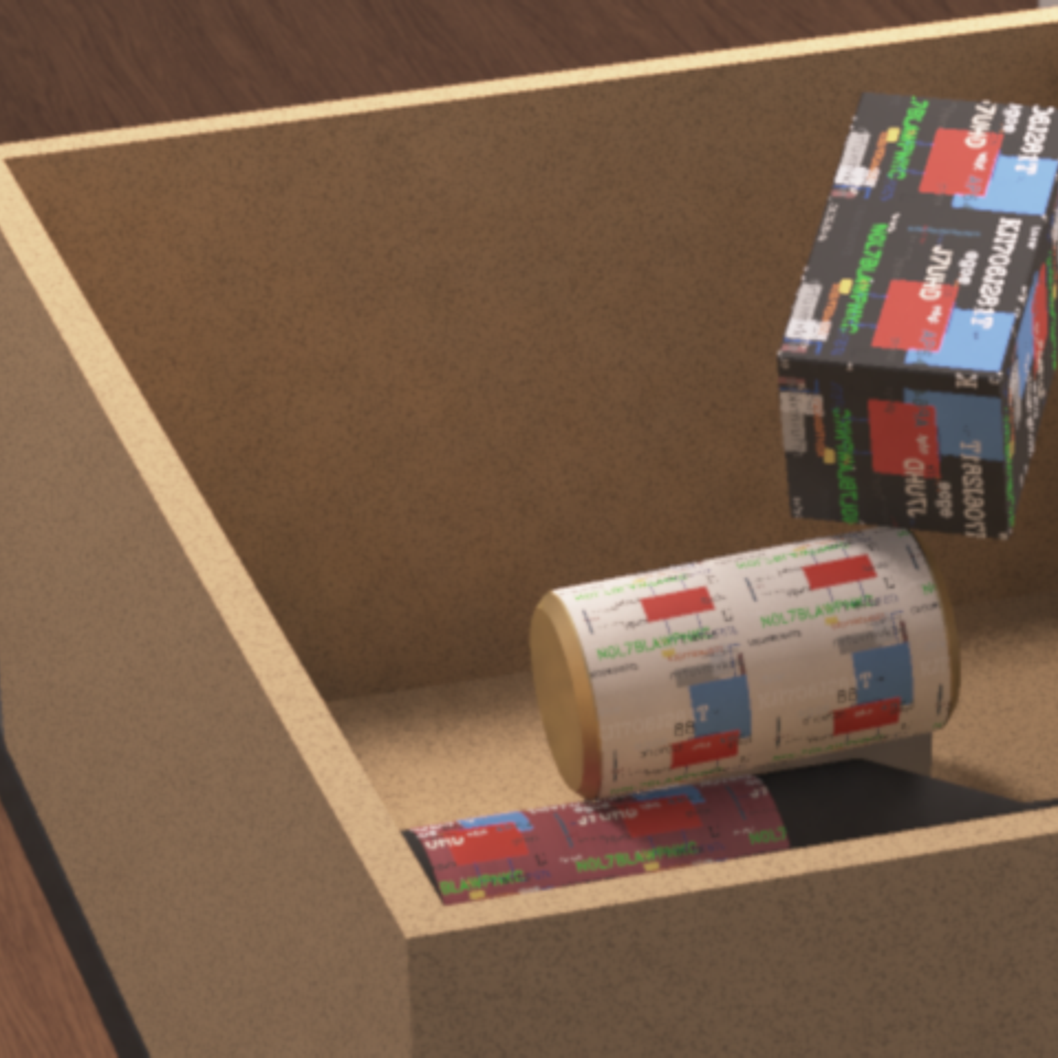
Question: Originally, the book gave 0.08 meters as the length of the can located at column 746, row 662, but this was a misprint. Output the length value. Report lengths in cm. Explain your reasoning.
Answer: Distance from the camera ≈ 183.4 cm
Edge pixels: (538, 703), (953, 620)
Size in pixels = √((953 - 538)² + (703 - 620)²) = 423 px
Focal length ≈ 5930 px
Real size = distance from the camera × size in pixels / focal length = 183.4 × 423 / 5930 = 13.1 cm
